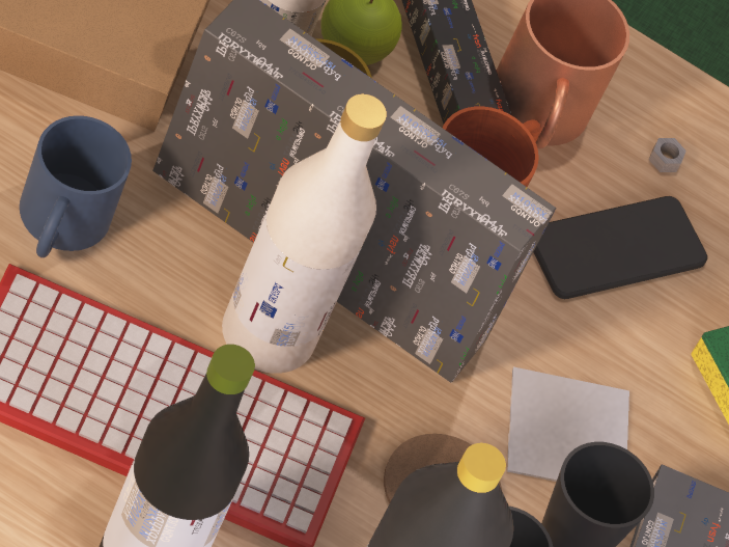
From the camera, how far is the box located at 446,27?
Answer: approx. 304 centimetres
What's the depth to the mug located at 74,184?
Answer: approx. 290 centimetres
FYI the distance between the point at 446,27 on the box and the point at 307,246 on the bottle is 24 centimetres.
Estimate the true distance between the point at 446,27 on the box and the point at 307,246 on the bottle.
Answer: 24 centimetres
